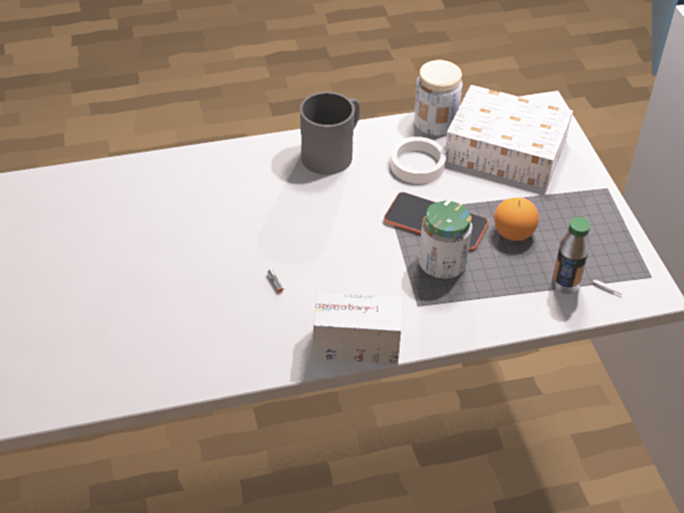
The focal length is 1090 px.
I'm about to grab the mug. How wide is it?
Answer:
In reality, the mug is 0.09 m wide.
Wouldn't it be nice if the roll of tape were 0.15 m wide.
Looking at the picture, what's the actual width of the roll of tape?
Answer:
The width across the roll of tape works out to 0.09 m.
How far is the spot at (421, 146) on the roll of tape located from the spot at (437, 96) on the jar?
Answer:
The direct distance between the spot at (421, 146) on the roll of tape and the spot at (437, 96) on the jar works out to 0.09 m.
